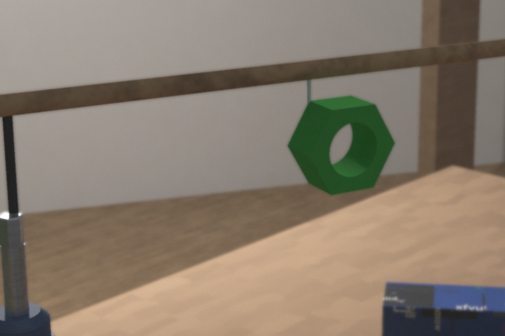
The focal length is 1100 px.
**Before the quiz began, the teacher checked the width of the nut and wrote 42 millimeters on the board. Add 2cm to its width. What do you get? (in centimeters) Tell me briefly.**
Going by the figure you gave, it's 6.2cm.

